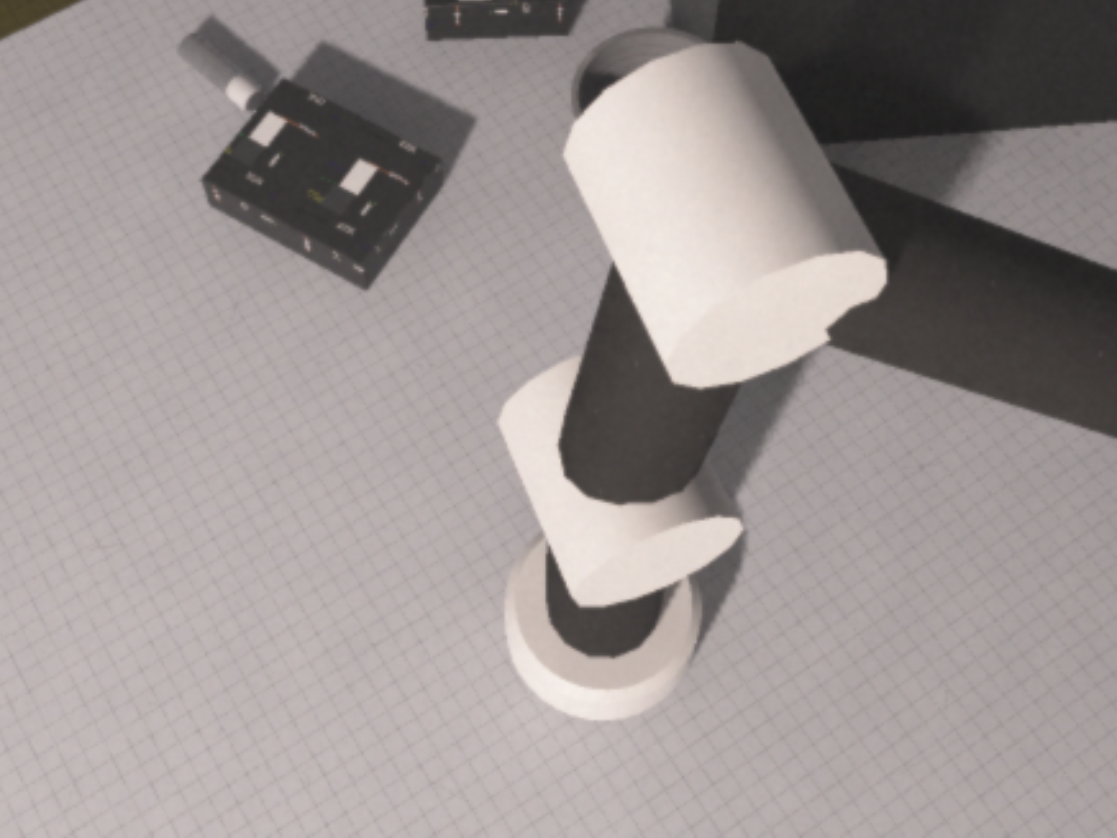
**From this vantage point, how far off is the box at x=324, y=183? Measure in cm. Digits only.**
80.6

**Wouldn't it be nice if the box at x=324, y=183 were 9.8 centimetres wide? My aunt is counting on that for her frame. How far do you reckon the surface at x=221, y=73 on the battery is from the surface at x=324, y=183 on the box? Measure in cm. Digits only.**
9

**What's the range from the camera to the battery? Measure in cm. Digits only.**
85.2

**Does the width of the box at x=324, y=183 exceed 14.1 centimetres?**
no

